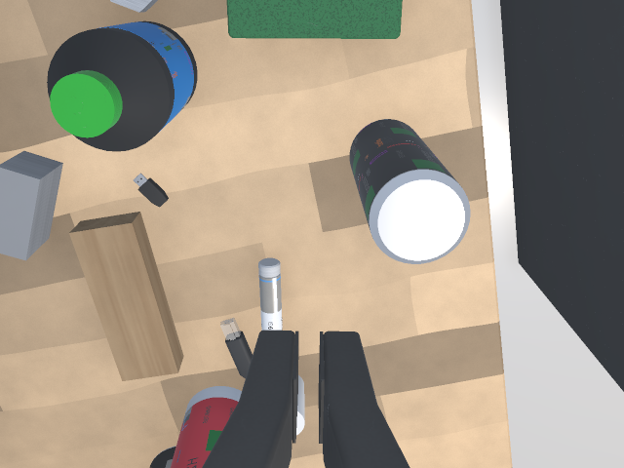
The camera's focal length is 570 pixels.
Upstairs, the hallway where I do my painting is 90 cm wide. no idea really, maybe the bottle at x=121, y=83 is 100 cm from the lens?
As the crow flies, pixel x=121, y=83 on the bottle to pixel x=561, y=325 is 133.1 cm.
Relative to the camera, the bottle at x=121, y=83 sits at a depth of 28.2 cm.
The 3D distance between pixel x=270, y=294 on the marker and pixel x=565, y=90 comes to 66.5 cm.
